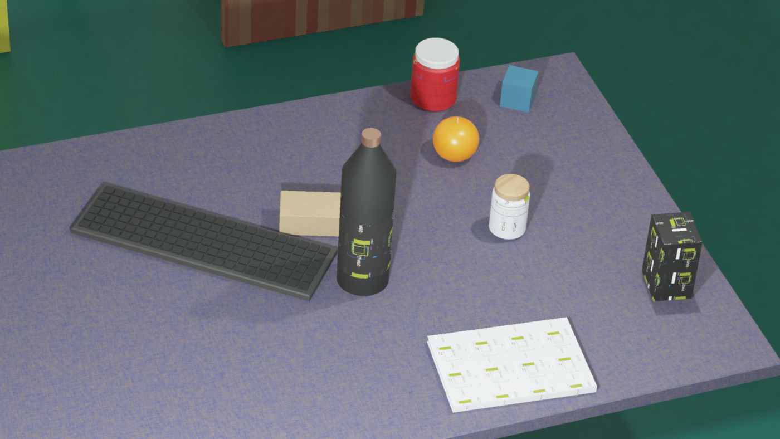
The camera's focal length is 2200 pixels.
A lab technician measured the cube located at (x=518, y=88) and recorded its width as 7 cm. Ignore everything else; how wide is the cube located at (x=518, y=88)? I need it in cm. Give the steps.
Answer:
Physical span = 7.0 cm (your figure)
Answer: 7.0 cm
